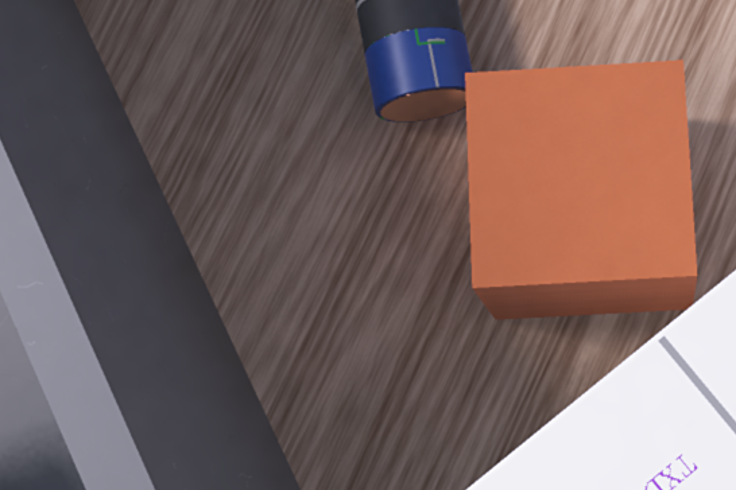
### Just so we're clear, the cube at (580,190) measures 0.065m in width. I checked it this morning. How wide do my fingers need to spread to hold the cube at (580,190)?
That's given as 0.065m.

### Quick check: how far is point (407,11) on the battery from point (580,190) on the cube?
0.094m

